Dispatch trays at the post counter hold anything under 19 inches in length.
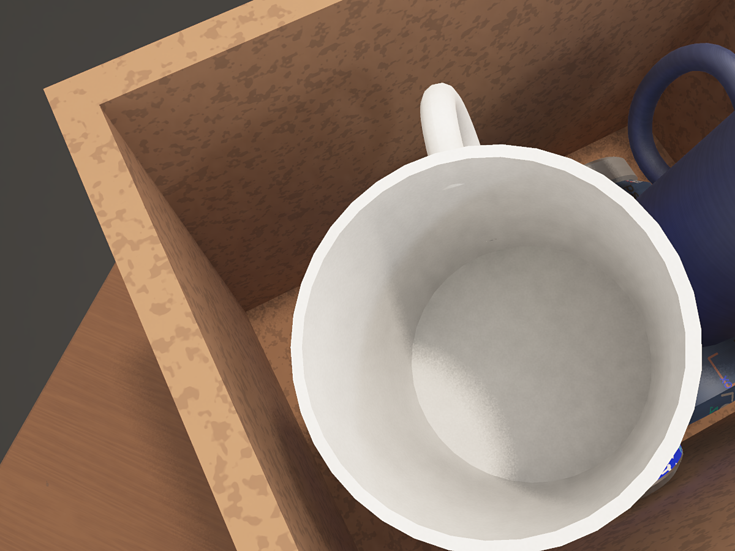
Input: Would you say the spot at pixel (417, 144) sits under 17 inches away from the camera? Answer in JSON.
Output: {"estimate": true}
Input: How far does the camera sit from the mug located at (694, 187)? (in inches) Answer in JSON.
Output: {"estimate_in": 9}
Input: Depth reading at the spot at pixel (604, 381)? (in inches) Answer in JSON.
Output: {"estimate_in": 9}
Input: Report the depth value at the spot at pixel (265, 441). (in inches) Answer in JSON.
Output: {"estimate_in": 7}
